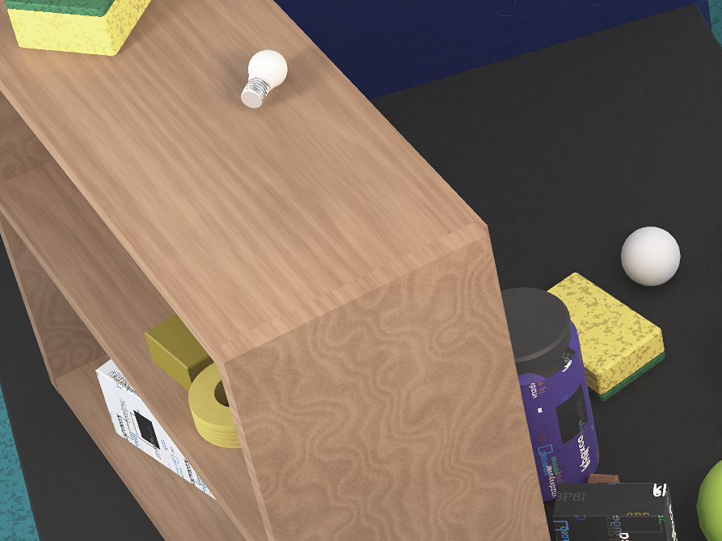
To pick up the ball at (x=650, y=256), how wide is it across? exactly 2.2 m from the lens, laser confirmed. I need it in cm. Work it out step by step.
Distance = 220.0 cm (given)
Opposite edges: (624, 269), (676, 243)
Apparent span = sqrt((676 - 624)^2 + (269 - 243)^2) = 58 px
Focal length: about 3120 px
Physical span = distance * apparent span / focal length = 220.0 * 58 / 3120 = 4.1 cm
